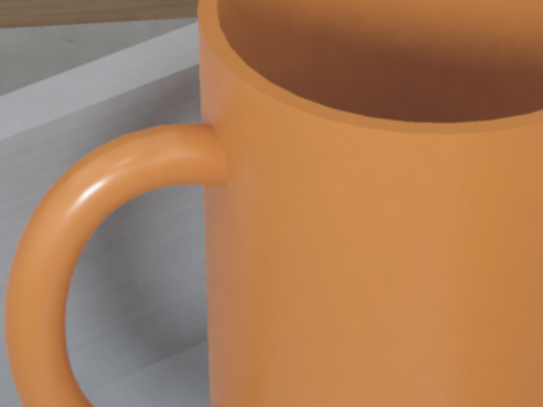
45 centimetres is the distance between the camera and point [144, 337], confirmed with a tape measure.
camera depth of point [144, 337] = 45 centimetres
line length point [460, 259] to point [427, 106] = 6 centimetres
